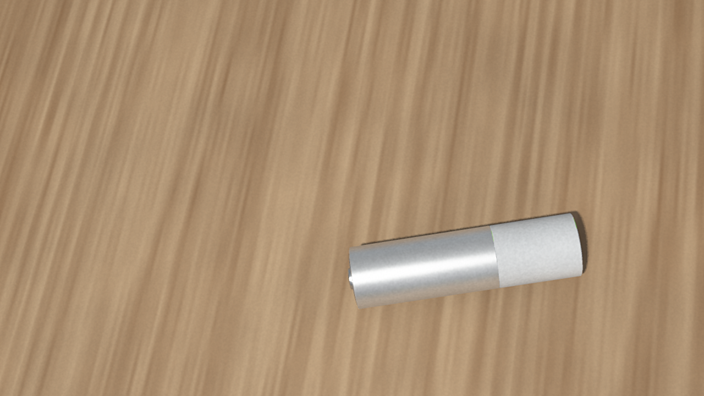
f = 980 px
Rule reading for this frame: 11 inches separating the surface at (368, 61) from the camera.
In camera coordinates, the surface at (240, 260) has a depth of 10.3 inches.
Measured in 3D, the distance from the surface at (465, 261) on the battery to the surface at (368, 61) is 2.8 inches.
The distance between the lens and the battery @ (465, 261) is 9.4 inches.
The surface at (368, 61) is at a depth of 11 inches.
